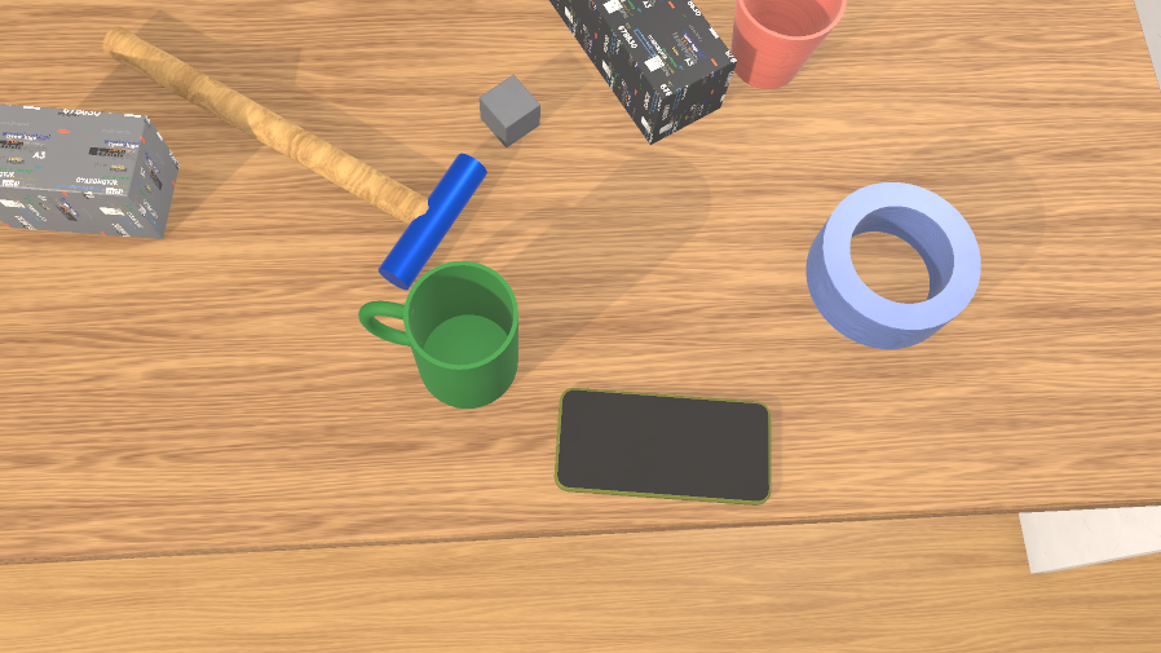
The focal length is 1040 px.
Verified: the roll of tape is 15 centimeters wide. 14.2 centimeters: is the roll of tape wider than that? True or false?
true
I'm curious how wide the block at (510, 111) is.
about 4.9 centimeters
